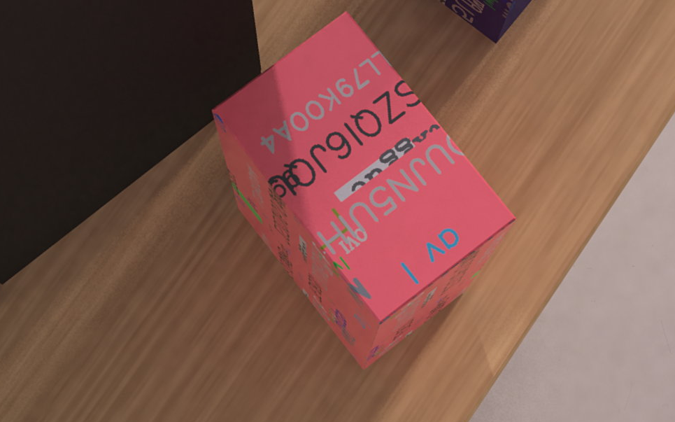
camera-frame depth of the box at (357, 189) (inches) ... 18.5
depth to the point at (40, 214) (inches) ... 23
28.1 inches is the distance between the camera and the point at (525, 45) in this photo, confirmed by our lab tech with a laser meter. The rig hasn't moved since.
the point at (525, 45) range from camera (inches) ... 28.1
